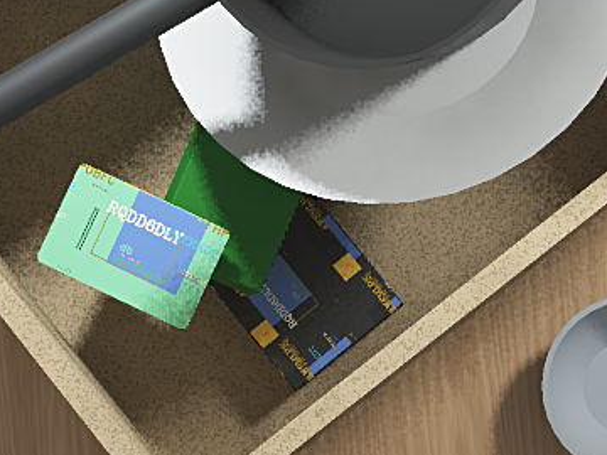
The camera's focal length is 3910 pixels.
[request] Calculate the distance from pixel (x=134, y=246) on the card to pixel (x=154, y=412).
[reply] Approx. 0.1 m.
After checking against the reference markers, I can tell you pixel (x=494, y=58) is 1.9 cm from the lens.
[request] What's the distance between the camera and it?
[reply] That 1.9 cm doesn't fit this picture. I'd estimate 1.9 m.
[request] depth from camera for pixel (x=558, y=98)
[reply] Approx. 1.9 m.
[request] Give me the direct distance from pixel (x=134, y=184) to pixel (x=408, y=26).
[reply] Approx. 0.2 m.
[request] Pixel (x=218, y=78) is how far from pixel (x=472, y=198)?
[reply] Approx. 0.2 m.
